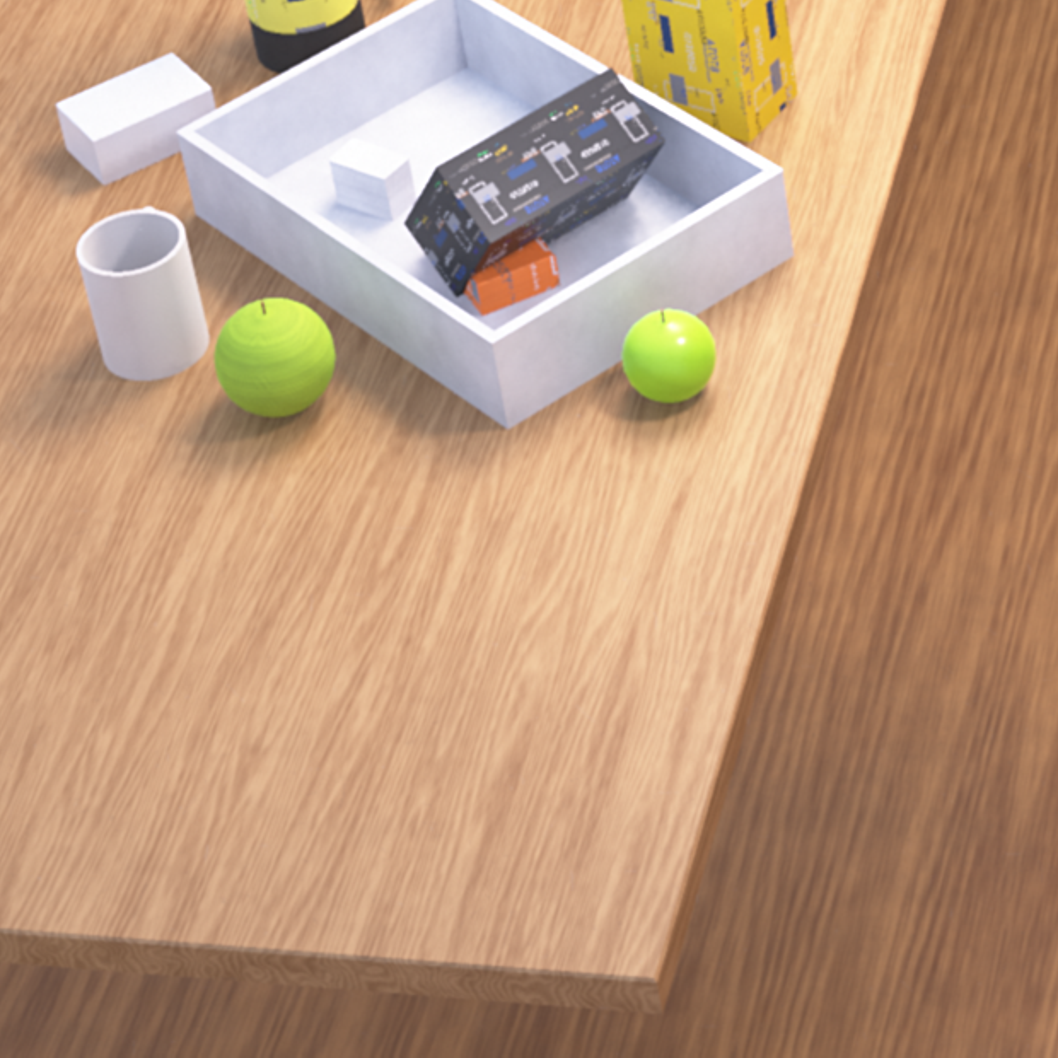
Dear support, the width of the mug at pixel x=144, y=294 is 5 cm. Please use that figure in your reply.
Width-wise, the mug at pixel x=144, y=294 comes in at 5 cm.
